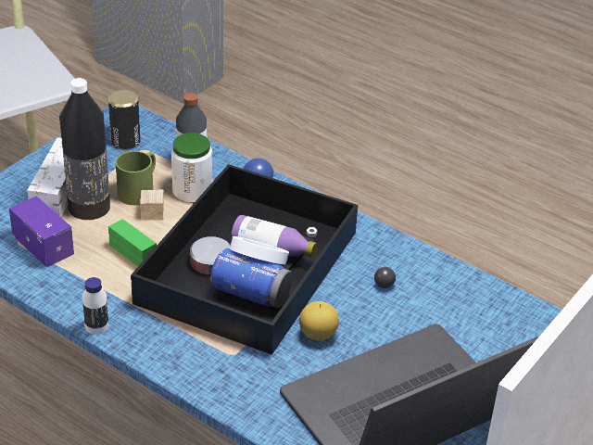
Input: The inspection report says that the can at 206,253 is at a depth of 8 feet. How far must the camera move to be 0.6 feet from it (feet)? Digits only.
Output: 7.4
